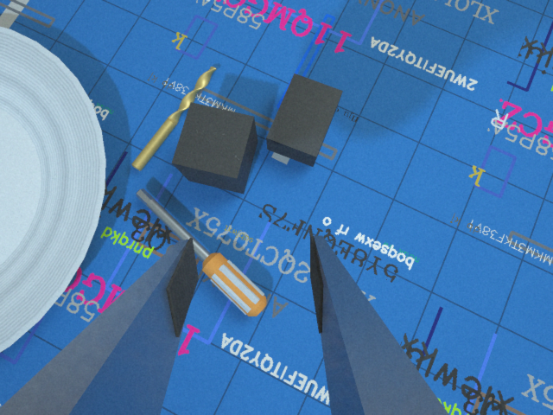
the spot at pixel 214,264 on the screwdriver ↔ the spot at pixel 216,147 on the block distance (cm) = 7
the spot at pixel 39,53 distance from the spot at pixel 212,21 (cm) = 11
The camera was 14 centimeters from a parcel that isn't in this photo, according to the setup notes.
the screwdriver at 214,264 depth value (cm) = 19
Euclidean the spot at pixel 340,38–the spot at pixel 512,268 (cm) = 19
